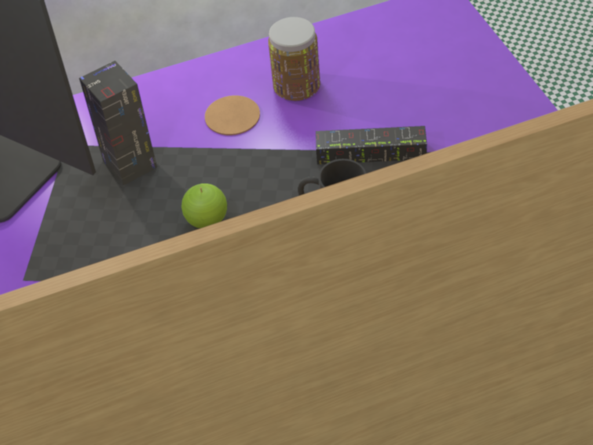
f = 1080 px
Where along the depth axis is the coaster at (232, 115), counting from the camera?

around 1.92 m

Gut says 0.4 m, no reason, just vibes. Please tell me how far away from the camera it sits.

around 1.92 m

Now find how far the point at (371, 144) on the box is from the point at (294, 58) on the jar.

around 0.21 m

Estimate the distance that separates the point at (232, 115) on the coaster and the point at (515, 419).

around 0.71 m

